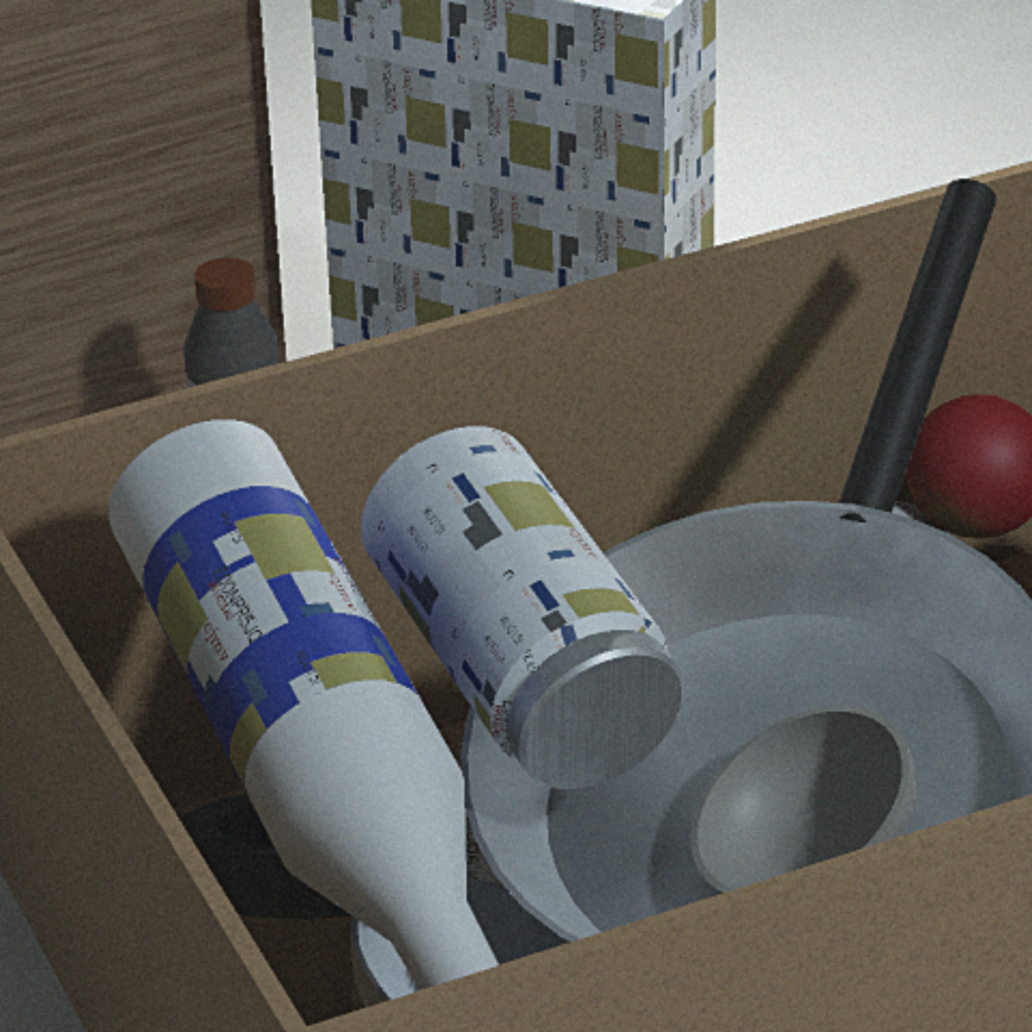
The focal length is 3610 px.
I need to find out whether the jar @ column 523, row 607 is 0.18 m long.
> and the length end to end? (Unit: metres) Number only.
0.16
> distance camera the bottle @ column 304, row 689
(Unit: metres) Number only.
1.36
